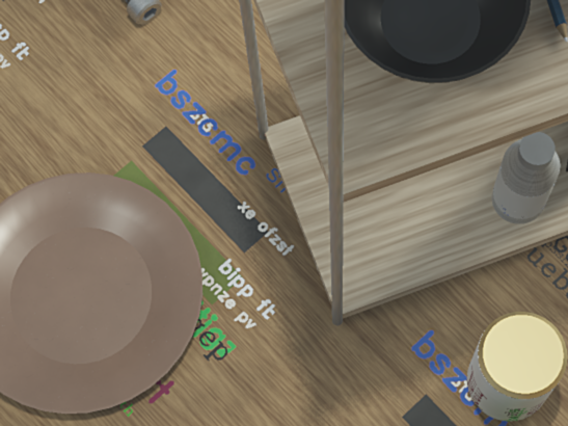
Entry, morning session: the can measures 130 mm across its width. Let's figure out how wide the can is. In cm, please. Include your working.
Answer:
Physical span ≈ 13.0 cm (as stated)
Answer: 13.0 cm
